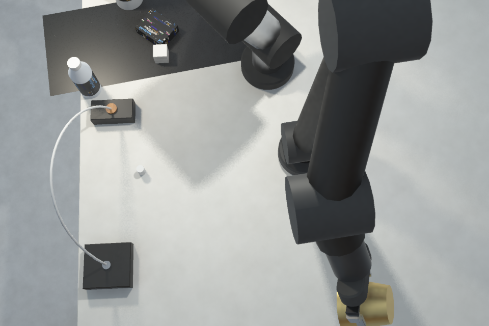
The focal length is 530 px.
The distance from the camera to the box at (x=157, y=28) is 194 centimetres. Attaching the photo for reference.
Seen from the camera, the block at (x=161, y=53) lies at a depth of 190 centimetres.
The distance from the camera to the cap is 178 centimetres.
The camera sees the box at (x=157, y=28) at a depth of 194 centimetres.
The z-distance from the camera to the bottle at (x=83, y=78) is 177 centimetres.
